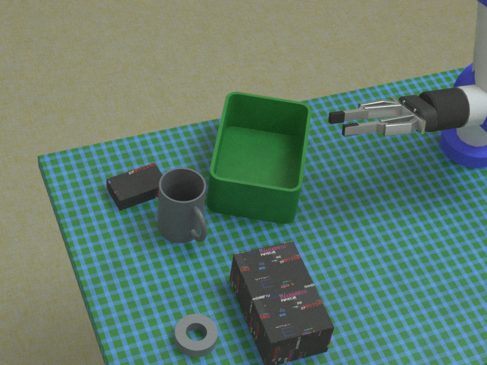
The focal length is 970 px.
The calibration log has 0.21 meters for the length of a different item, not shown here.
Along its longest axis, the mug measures 0.12 meters.
